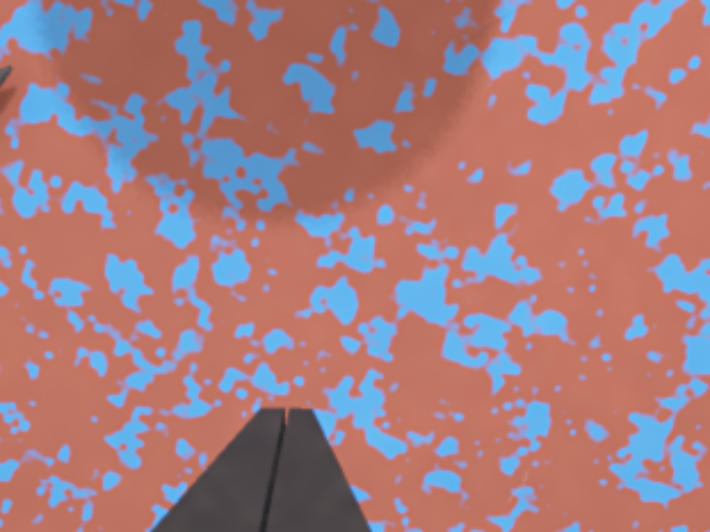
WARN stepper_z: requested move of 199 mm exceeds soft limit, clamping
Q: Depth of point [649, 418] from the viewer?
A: 170 mm
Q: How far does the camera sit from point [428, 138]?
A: 150 mm
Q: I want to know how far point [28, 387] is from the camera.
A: 168 mm
